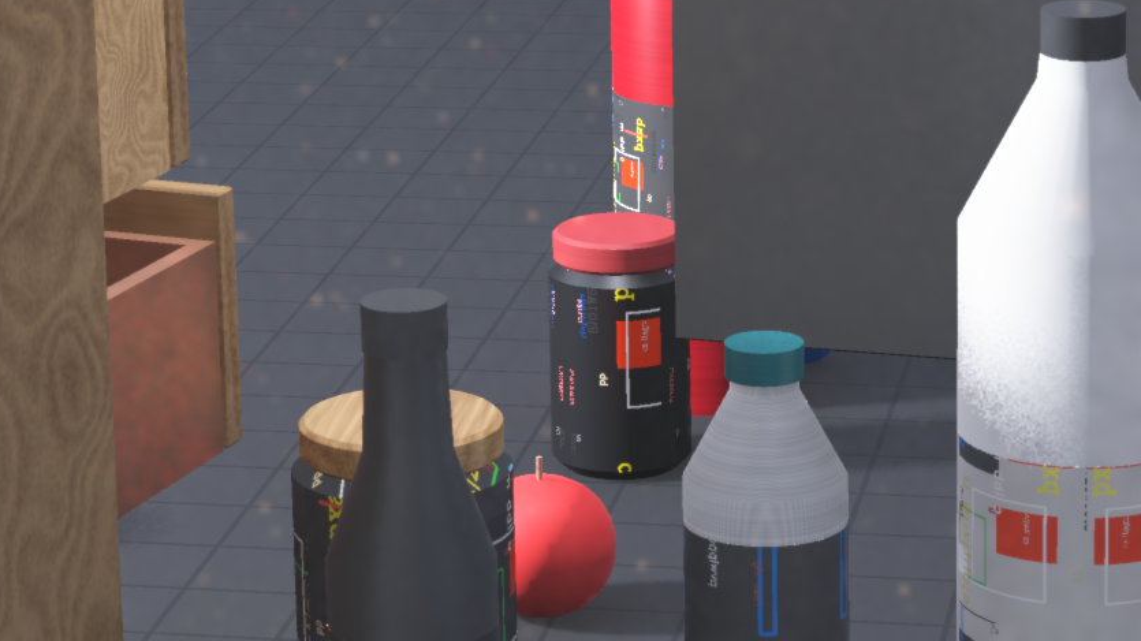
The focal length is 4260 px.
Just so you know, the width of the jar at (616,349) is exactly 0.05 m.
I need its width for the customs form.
0.05 m
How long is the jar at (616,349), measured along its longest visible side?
0.1 m end to end.
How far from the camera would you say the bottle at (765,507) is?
It's 1.22 m away.
